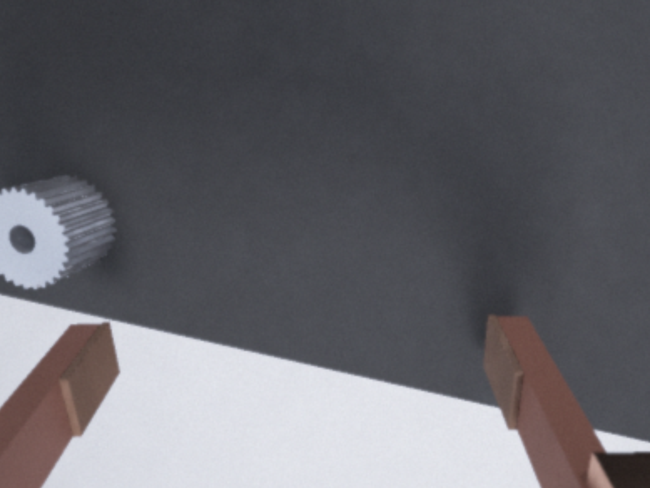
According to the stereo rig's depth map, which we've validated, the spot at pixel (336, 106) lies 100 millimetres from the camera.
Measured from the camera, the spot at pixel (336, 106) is 100 millimetres away.
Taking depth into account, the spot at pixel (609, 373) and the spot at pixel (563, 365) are 8 millimetres apart.
